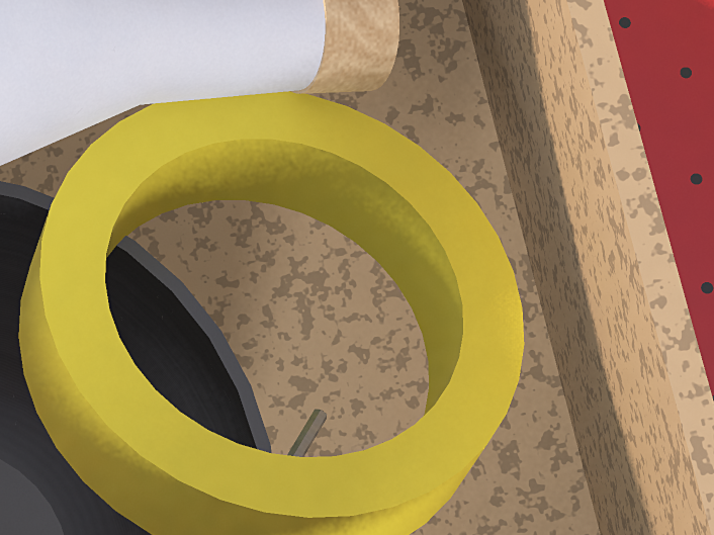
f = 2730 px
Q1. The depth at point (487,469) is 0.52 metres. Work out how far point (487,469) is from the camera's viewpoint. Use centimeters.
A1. The camera is 52 cm from point (487,469).

